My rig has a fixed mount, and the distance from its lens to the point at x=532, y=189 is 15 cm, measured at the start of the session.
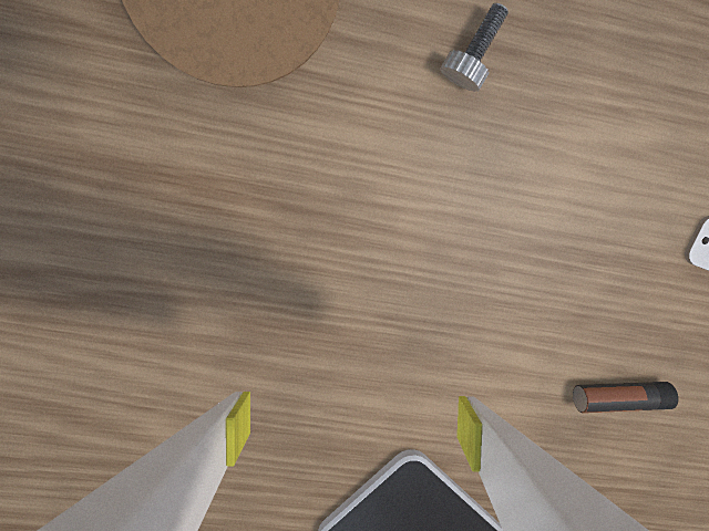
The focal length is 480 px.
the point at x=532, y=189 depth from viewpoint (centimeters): 15
